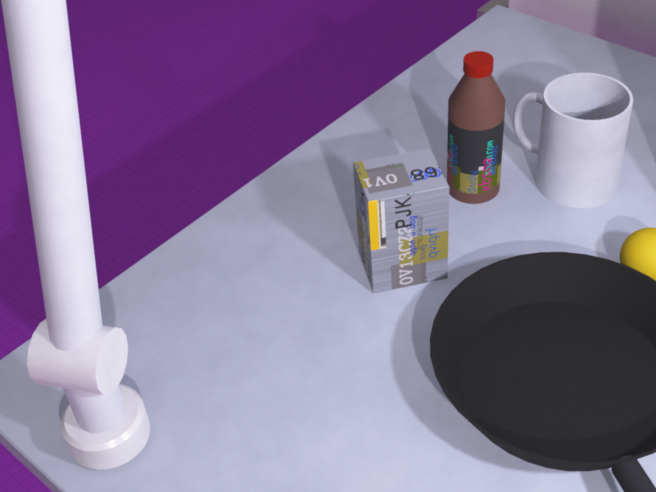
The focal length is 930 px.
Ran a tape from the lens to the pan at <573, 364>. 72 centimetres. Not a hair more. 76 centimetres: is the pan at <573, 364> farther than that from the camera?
Nope
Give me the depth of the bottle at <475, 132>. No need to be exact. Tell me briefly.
It's 82 centimetres away.
